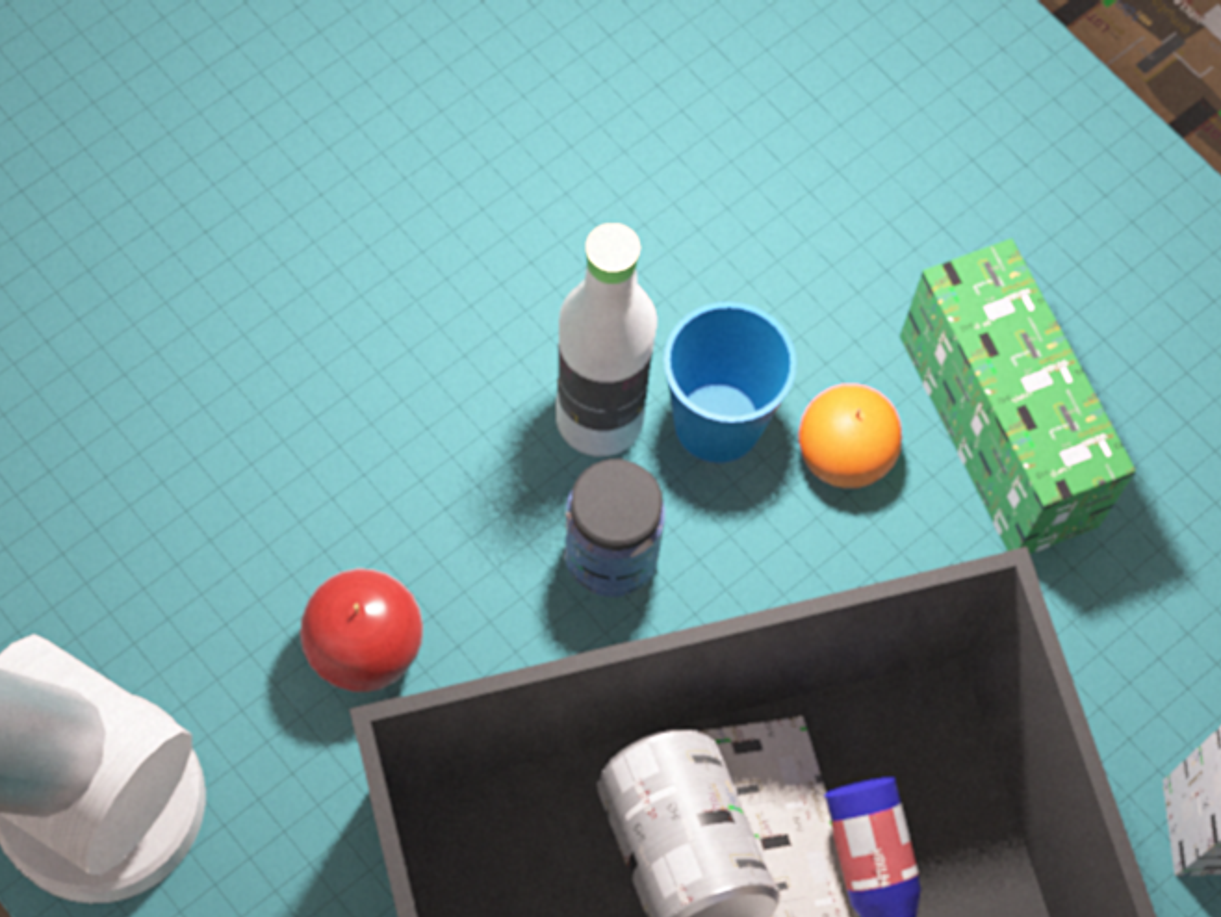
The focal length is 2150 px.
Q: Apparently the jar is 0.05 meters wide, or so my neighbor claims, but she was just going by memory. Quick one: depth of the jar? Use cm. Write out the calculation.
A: Real span ~ 6.0 cm
Endpoints: (566, 521), (662, 534)
Span in pixels = sqrt((662 - 566)**2 + (534 - 521)**2) = 97 px
Depth = focal length * real span / span in pixels = 2150 * 6.0 / 97 = 133.0 cm
